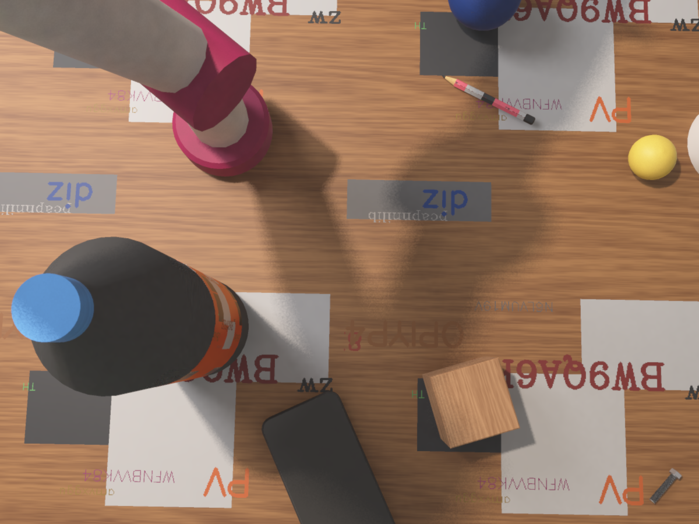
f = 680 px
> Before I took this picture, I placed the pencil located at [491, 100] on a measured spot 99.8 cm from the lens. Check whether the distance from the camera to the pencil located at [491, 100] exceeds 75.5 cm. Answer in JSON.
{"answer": true}
